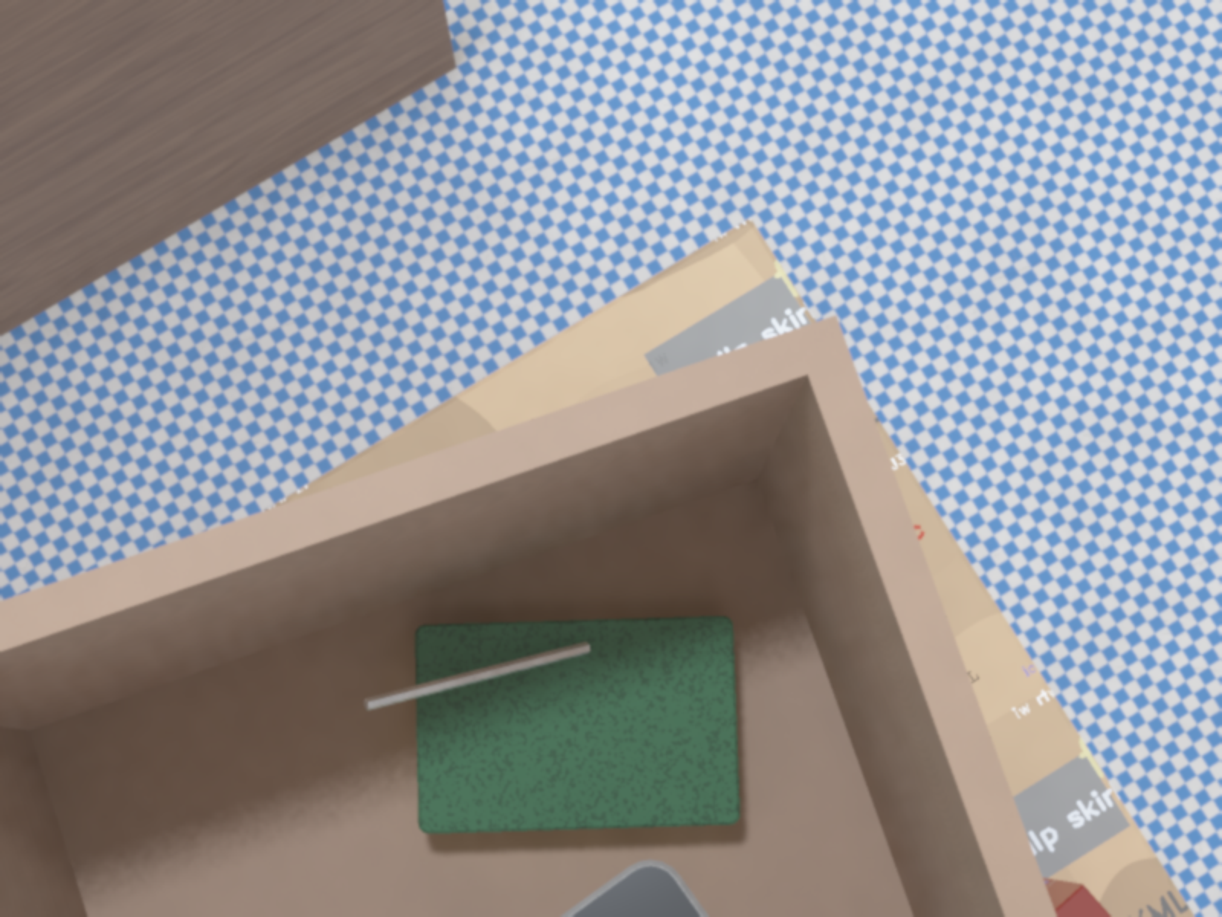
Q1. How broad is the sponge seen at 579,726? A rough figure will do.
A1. Approximately 7 cm

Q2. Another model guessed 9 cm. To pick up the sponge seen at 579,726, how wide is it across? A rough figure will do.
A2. Approximately 7 cm

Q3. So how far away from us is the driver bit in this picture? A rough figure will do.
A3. Approximately 82 cm

